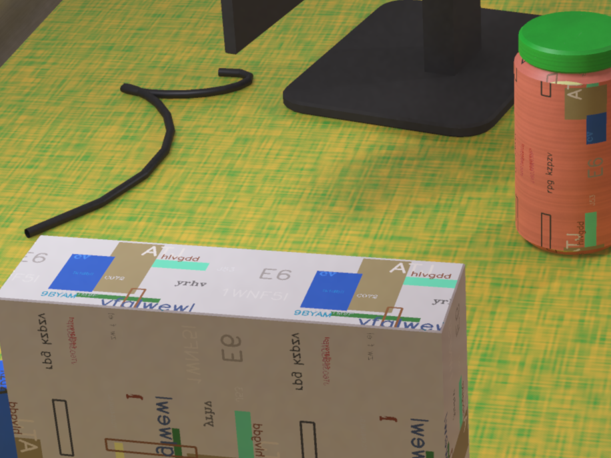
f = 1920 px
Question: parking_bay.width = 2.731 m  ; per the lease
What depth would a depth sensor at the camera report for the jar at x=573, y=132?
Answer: Approx. 1.176 m.

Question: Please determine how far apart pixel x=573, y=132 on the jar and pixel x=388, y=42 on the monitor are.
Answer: Approx. 0.371 m.

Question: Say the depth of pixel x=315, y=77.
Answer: Approx. 1.471 m.

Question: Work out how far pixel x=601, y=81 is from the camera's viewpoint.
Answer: Approx. 1.163 m.

